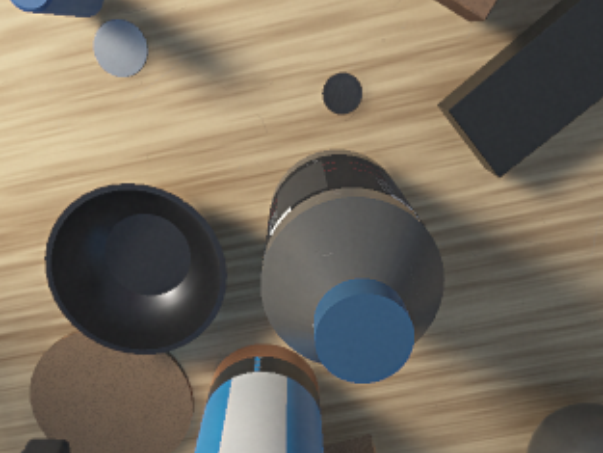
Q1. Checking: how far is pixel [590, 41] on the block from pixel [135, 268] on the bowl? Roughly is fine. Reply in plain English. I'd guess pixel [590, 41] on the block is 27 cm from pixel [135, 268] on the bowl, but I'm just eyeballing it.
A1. Taking depth into account, pixel [590, 41] on the block and pixel [135, 268] on the bowl are 24 cm apart.

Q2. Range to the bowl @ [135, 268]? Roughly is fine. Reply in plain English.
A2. The depth of the bowl @ [135, 268] is 33 cm.

